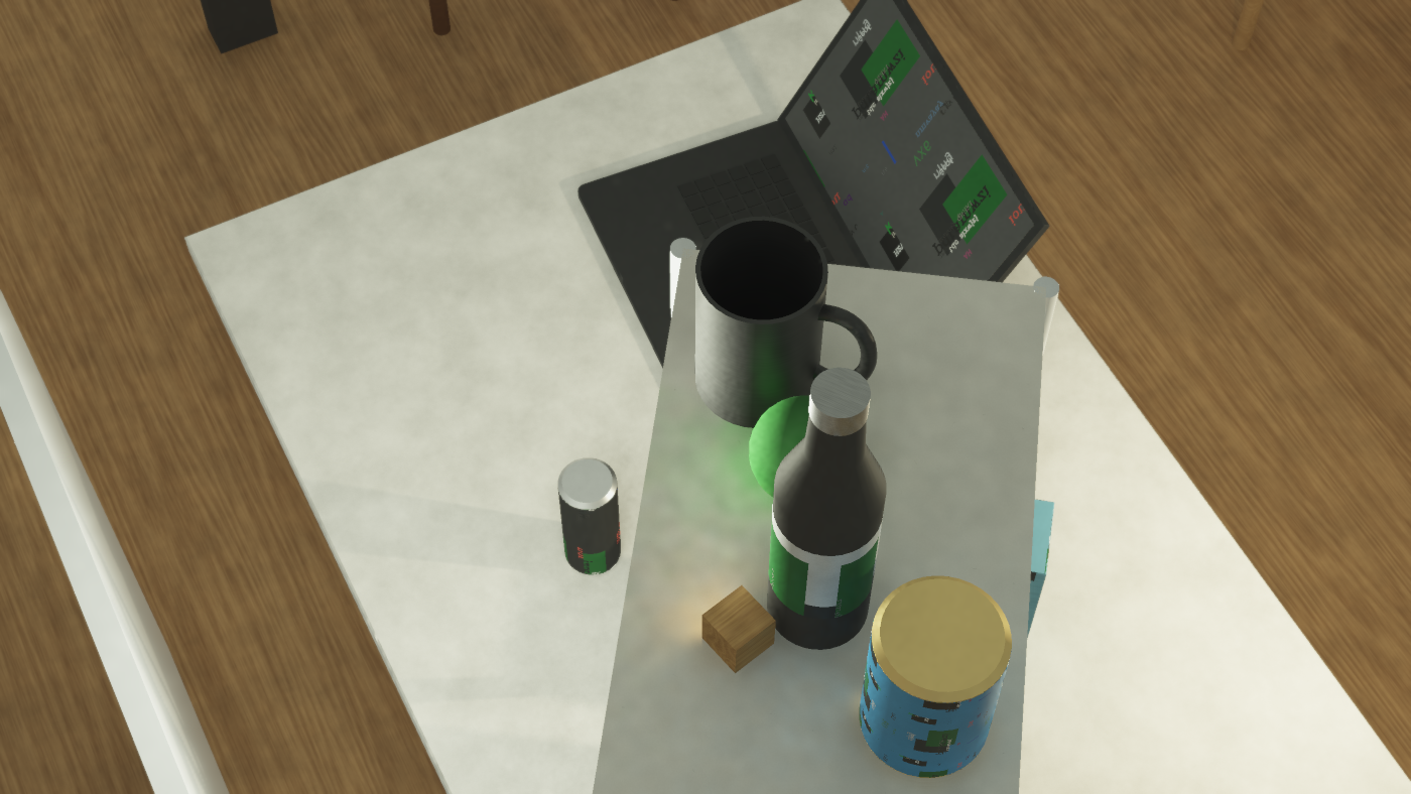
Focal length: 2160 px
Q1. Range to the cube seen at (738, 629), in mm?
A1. 1228

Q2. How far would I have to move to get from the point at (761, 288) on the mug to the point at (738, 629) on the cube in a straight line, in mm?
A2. 228

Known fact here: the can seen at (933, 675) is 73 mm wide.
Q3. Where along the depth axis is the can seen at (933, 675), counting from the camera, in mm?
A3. 1157

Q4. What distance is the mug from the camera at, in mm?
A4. 1375

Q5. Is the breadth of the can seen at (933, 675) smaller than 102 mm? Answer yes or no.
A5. yes

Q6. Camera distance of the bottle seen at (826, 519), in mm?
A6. 1163

